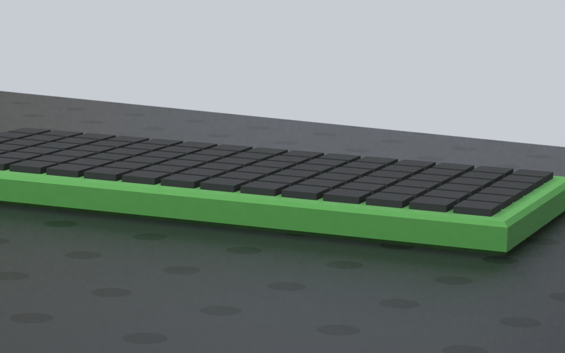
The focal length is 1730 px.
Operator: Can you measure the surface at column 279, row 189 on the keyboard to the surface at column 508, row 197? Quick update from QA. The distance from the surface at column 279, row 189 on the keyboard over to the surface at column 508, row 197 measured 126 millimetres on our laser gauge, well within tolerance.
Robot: 126 millimetres.
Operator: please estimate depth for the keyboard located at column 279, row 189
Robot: 961 millimetres.
